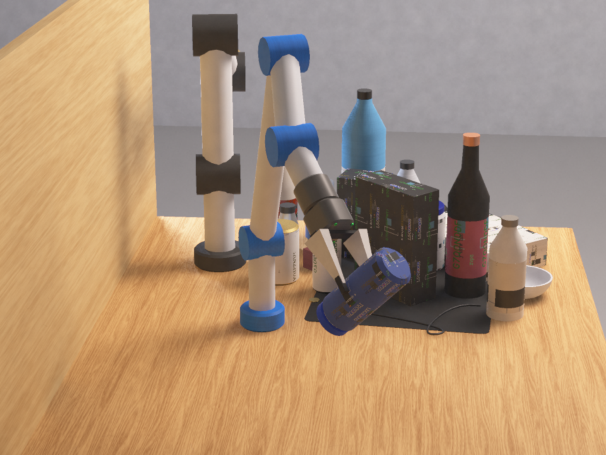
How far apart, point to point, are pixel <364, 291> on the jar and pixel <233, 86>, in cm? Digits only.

90

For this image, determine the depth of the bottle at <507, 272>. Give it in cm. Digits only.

237

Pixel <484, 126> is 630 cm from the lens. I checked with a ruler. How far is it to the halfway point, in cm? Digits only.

315

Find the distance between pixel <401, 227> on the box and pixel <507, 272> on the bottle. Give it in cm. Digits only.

21

